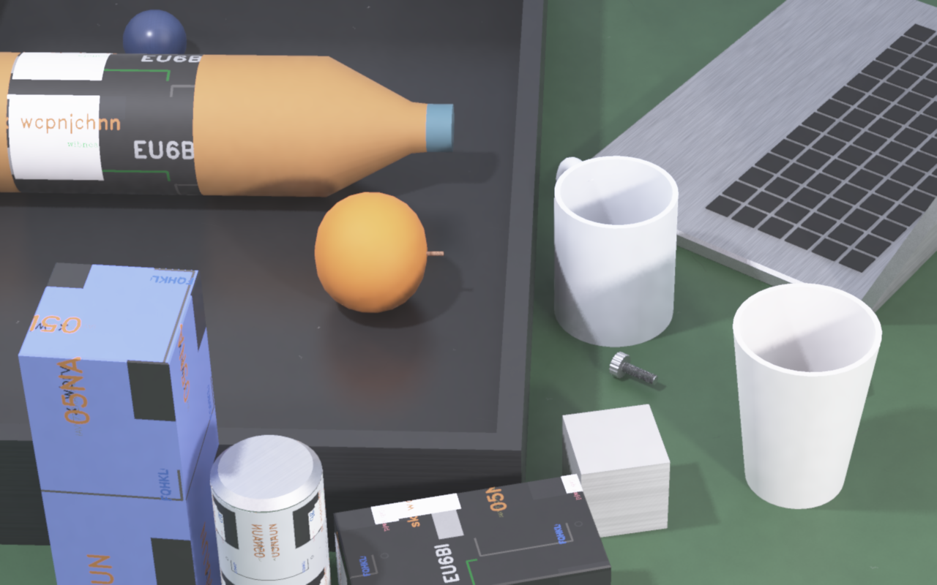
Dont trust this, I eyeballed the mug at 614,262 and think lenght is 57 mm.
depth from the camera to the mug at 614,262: 1397 mm.
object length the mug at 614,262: 111 mm.
